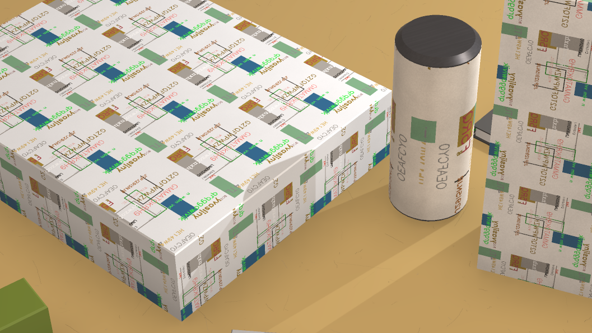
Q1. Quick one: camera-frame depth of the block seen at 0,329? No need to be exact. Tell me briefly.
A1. It's roughly 74 cm from the lens.

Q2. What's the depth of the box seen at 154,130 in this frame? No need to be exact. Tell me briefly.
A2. It's roughly 85 cm from the lens.

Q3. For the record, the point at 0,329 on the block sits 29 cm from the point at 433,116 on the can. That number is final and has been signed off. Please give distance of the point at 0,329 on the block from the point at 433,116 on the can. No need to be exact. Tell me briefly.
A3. Straight line: 29 cm.

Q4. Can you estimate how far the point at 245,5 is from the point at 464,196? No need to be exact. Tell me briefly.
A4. It comes to 30 cm.

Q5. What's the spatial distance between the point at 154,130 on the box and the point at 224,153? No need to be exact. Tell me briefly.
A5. It comes to 5 cm.

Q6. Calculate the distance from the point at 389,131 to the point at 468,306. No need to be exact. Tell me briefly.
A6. I get 15 cm.

